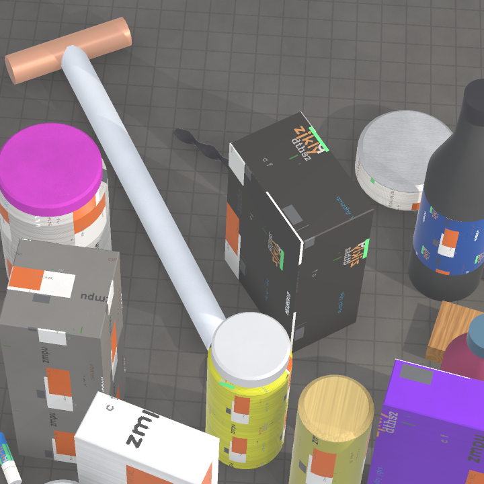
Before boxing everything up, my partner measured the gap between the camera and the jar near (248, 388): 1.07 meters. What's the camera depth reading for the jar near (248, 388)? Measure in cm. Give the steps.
Distance from the camera ≈ 107.0 cm (from the question)
So the depth is 107.0 cm.
